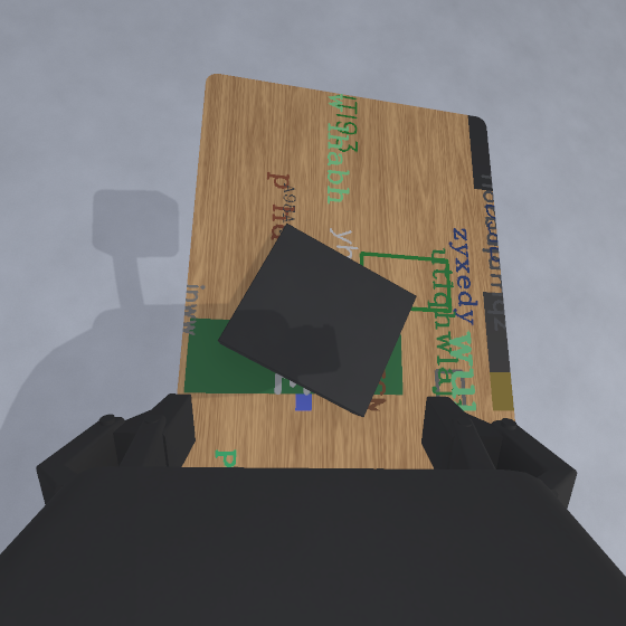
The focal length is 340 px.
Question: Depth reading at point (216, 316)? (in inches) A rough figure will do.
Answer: 10

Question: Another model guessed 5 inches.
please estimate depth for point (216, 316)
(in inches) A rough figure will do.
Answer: 10

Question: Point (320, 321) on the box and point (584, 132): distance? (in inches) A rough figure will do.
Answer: 15

